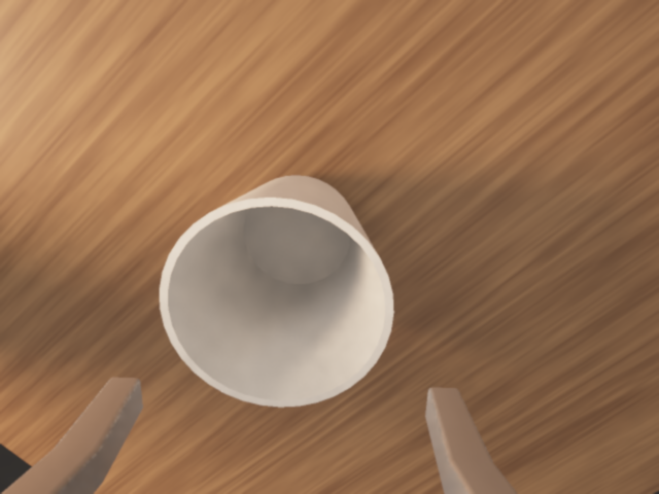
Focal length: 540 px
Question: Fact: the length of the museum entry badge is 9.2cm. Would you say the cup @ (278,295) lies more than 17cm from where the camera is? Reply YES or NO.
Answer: YES

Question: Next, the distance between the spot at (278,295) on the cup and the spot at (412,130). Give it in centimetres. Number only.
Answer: 10.3

